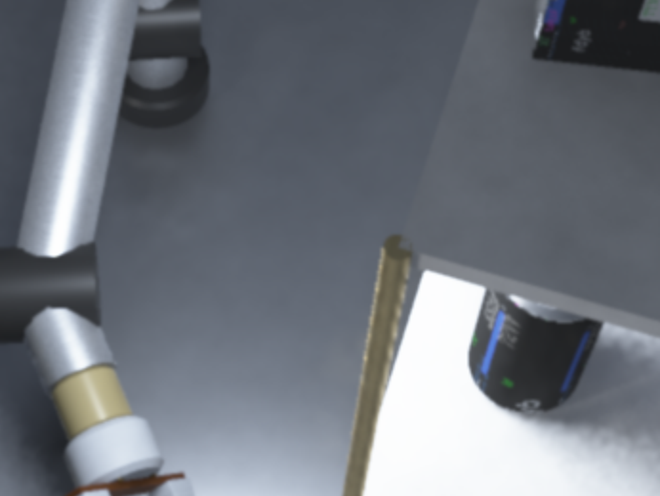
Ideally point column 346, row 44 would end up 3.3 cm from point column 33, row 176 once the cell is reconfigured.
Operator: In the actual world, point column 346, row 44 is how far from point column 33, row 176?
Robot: approximately 39.1 cm
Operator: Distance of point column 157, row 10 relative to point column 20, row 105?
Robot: approximately 17.6 cm
